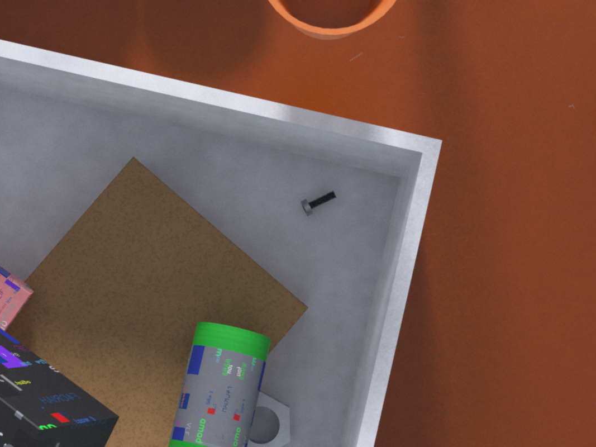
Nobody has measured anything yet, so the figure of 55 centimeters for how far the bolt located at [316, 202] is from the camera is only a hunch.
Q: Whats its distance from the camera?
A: 105.6 centimeters.
